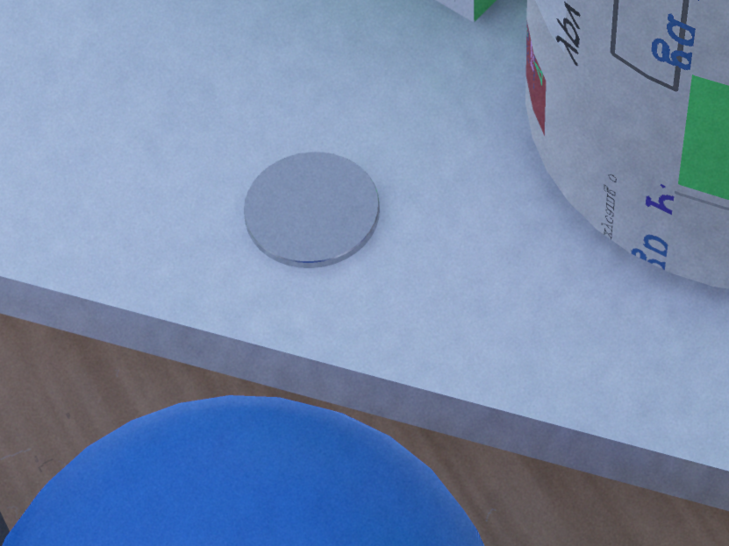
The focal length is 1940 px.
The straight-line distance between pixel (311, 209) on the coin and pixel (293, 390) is 3.1 centimetres.
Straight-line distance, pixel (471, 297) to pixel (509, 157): 2.9 centimetres.
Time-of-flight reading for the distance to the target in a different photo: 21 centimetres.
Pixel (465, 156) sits 33.6 centimetres from the camera.
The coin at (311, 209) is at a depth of 32.9 centimetres.
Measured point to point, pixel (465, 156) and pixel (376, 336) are 3.9 centimetres apart.
